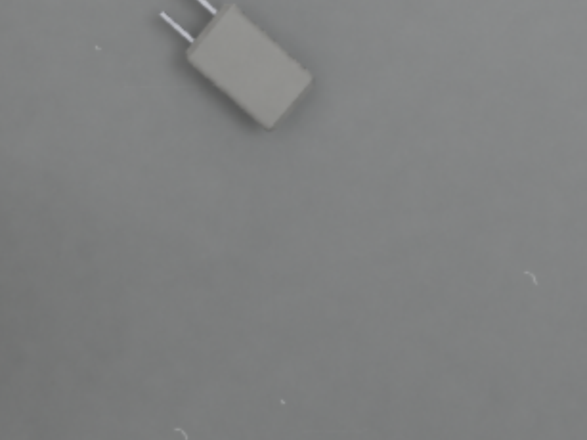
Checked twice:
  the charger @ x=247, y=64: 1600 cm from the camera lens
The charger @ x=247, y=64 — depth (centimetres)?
About 29.5 cm, going by the photo. Is 1600 cm a typo?
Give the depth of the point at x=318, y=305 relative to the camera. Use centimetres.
33.6 cm.
